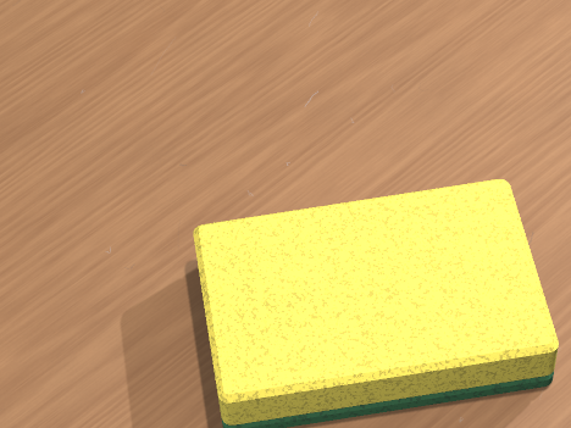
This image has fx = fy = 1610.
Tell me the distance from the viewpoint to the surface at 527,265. 527 millimeters
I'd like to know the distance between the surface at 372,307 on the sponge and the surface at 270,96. 120 millimeters
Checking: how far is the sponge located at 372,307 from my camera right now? 520 millimeters
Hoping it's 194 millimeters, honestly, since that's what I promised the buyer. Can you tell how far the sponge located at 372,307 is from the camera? 520 millimeters
